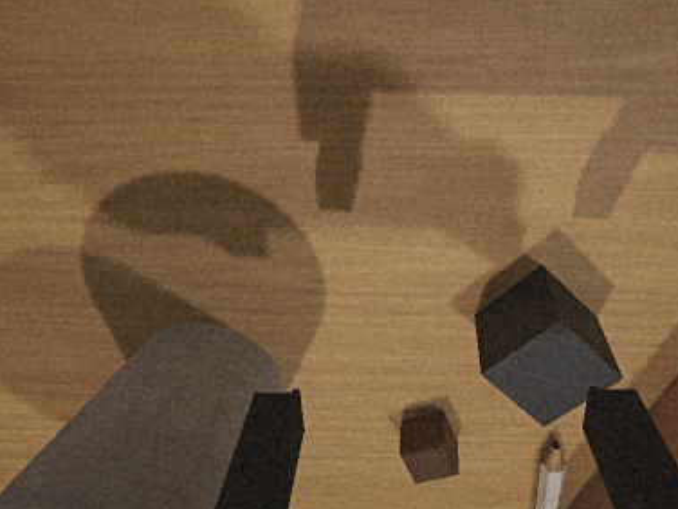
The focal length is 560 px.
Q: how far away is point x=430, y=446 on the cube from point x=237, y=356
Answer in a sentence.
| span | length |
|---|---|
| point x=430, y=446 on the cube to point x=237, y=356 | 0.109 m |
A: The vector from point x=430, y=446 on the cube to point x=237, y=356 has a length of 0.109 m.
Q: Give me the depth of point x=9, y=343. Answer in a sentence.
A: Seen from the camera, point x=9, y=343 lies at a depth of 0.328 m.
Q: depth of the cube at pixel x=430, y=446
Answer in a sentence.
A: Along the camera's viewing axis, the cube at pixel x=430, y=446 is 0.291 m out.
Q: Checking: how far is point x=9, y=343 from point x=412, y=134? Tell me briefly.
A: Straight-line distance, point x=9, y=343 to point x=412, y=134: 0.248 m.
